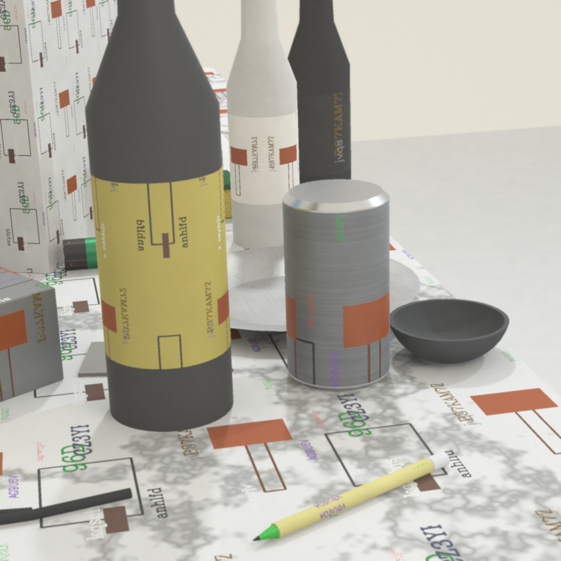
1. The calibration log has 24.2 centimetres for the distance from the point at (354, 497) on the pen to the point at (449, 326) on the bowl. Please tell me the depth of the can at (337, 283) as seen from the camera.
About 72.6 centimetres
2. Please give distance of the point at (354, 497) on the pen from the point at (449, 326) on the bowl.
24.2 centimetres
